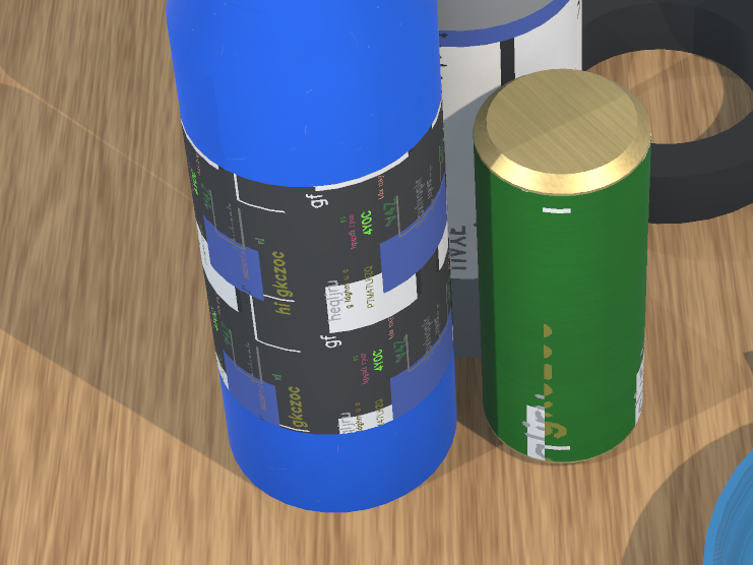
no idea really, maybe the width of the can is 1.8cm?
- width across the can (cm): 5.2
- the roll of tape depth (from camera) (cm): 94.5
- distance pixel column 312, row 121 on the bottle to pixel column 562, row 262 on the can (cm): 10.2
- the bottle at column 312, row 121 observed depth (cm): 68.3
